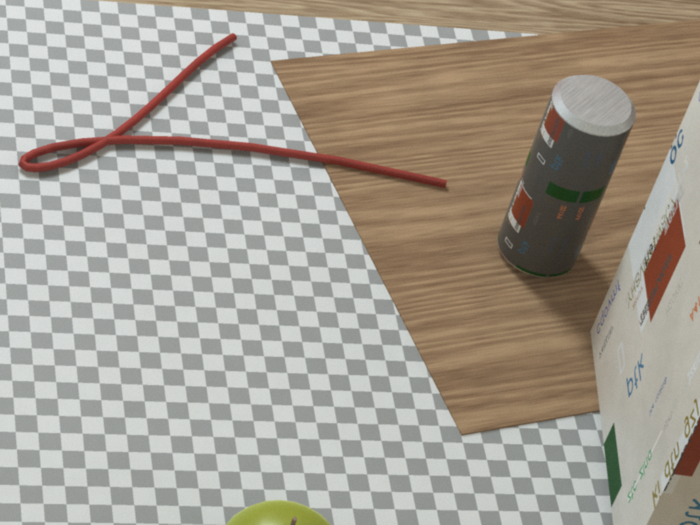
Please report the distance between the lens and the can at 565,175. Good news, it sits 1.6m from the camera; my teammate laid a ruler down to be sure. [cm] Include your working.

Depth: about 160.0 cm (given)
There's nothing to calculate: the depth is 160.0 cm.
